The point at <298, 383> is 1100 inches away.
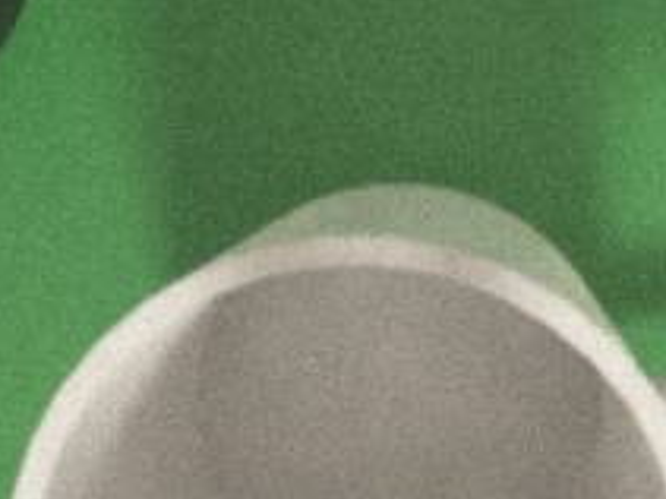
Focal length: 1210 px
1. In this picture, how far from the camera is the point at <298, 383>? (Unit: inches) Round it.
About 8 inches, going by the photo. Is 1100 inches a typo?
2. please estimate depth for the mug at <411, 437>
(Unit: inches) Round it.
8 inches
